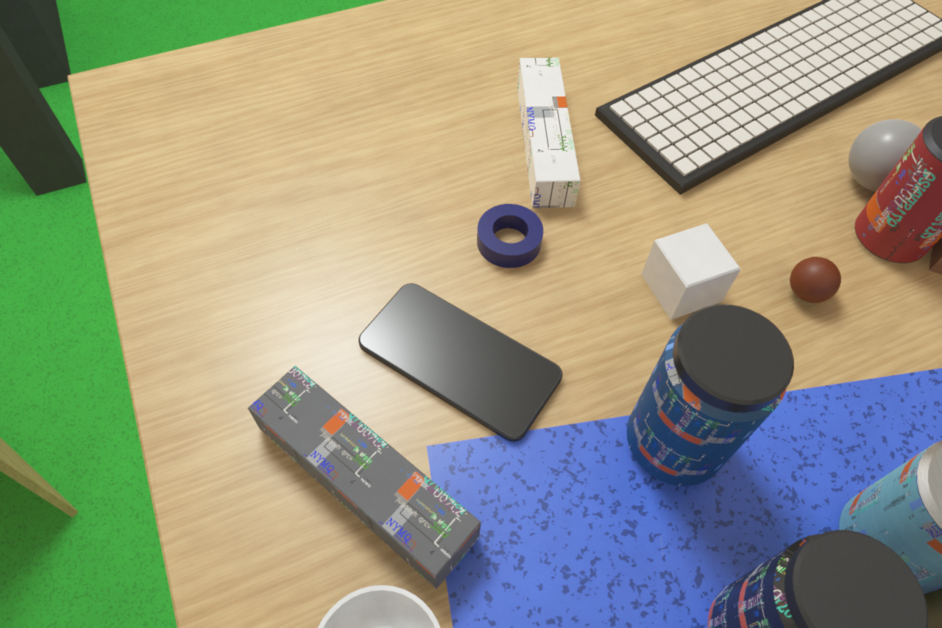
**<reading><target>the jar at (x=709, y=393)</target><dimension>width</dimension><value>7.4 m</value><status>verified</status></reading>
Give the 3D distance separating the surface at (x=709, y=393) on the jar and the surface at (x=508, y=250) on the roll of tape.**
Around 25.2 cm, point to point.

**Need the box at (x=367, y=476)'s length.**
It comes to about 18.4 cm.

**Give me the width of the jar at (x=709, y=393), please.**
I think there's been a mix-up: it looks like 7.4 cm, not 7.4 m.

